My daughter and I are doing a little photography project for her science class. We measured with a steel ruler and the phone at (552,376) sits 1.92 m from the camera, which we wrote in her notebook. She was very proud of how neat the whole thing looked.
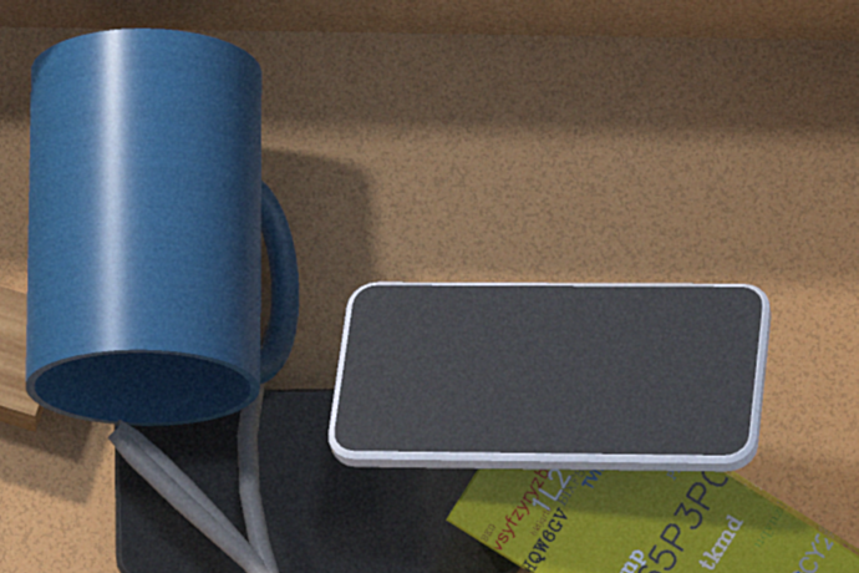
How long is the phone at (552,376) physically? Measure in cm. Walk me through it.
Distance from the camera ≈ 192.0 cm, as given
Endpoints: (338, 373), (765, 378)
Apparent size = √((765 - 338)² + (378 - 373)²) = 427 px
Focal length ≈ 5820 px
Real size = distance from the camera · apparent size / focal length = 192.0 · 427 / 5820 = 14.1 cm
